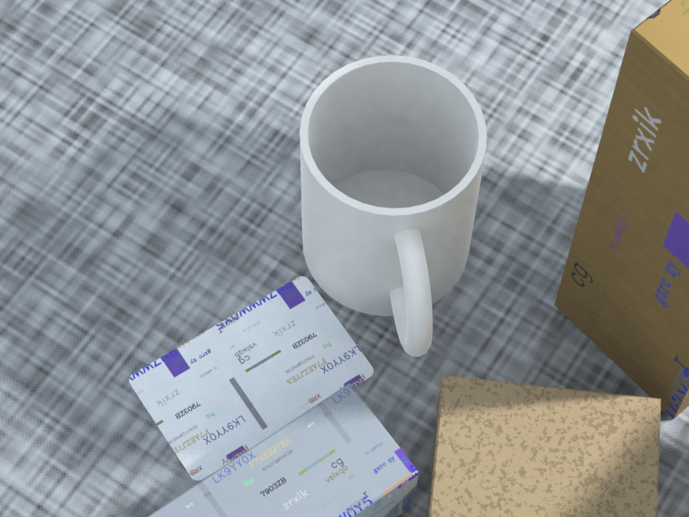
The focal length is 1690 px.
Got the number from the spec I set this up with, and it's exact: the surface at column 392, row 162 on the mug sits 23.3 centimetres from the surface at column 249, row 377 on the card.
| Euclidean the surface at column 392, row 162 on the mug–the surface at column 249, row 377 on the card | 23.3 centimetres |
